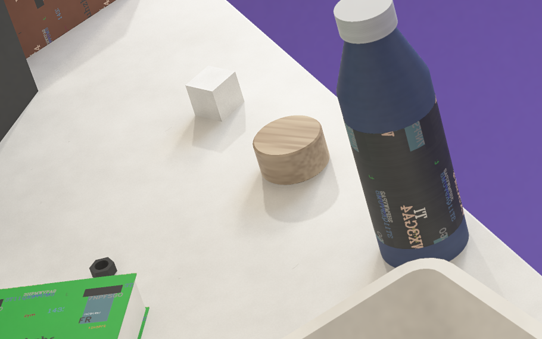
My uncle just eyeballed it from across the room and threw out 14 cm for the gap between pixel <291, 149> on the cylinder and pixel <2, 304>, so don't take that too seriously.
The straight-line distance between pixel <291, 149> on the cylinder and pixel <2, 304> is 19 cm.
